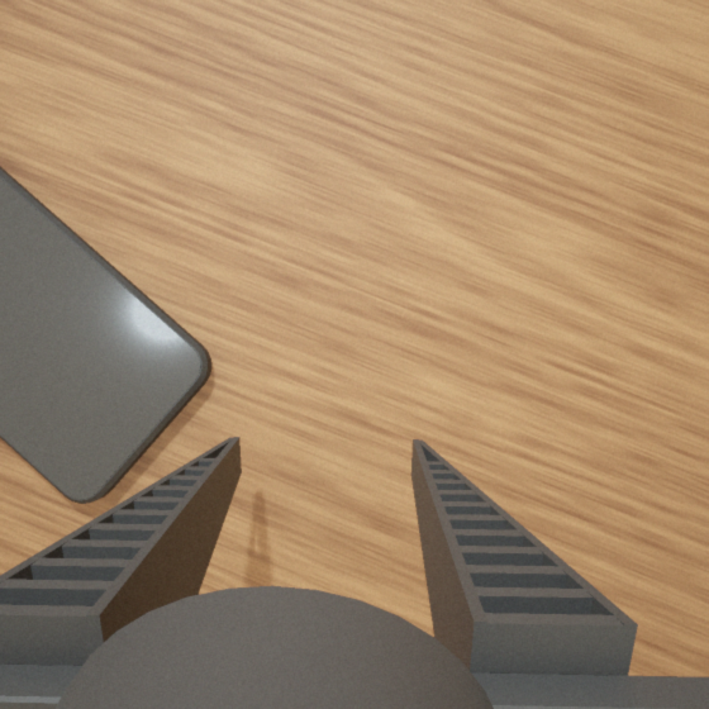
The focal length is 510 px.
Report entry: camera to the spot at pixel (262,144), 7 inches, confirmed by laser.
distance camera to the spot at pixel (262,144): 7 inches.
